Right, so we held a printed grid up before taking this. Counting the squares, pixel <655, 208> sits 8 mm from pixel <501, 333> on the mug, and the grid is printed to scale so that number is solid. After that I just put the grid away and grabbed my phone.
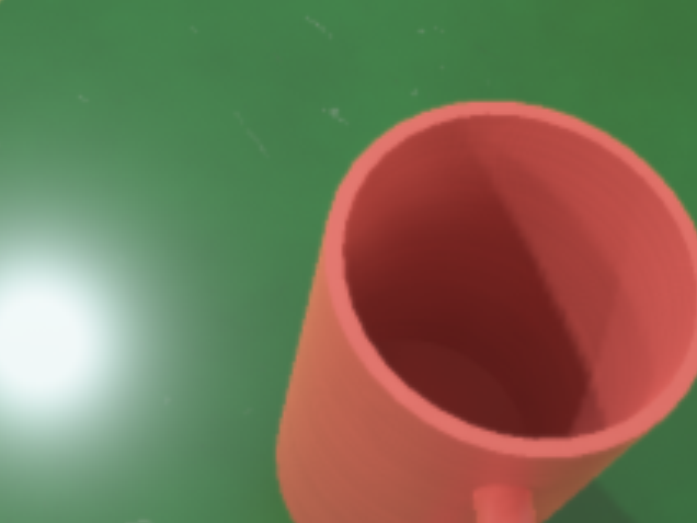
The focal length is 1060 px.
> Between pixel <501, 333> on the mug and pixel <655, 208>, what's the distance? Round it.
That 8 mm doesn't fit this picture. I'd estimate 8 centimetres.
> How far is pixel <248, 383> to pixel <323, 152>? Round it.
8 centimetres
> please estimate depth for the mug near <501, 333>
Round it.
27 centimetres
